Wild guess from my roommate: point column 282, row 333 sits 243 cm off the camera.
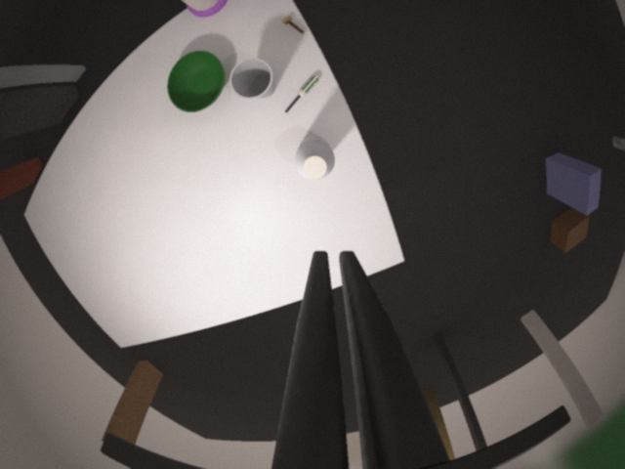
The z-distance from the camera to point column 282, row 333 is 191.1 cm.
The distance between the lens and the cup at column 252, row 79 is 39.3 cm.
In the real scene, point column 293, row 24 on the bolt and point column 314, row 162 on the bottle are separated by 31 cm, point to point.
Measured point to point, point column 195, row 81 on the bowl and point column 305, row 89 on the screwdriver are 23.1 cm apart.
